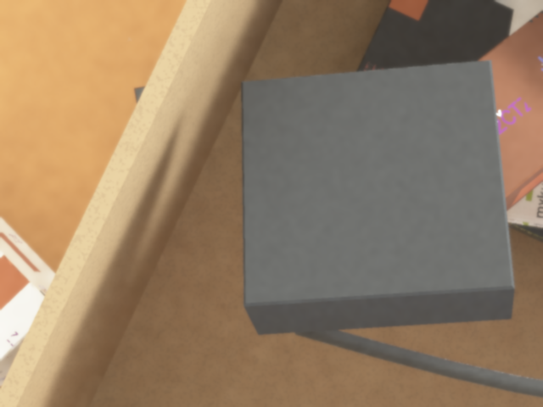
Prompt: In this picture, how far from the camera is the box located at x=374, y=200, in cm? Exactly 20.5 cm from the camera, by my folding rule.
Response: 20.5

